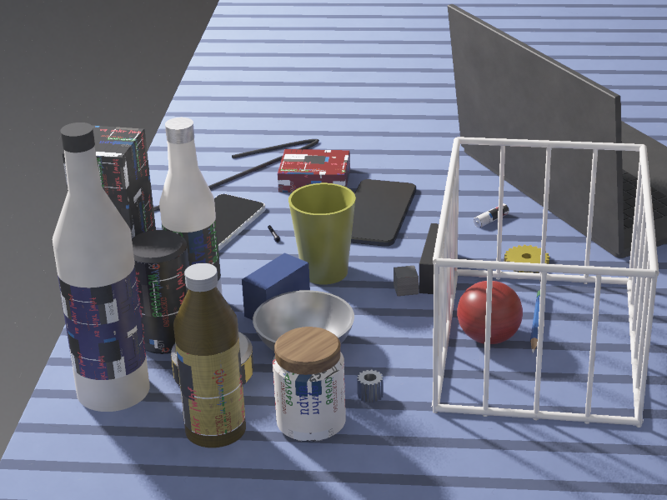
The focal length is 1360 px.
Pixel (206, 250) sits 1.49 m from the camera.
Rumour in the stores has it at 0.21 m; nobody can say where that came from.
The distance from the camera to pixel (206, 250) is 1.49 m.
